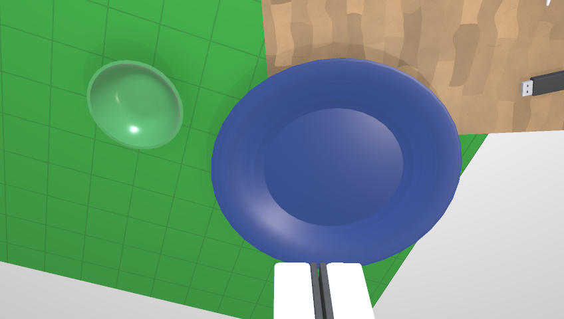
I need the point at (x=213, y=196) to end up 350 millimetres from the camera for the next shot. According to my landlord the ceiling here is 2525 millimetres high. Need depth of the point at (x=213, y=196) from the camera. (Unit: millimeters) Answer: 467 millimetres
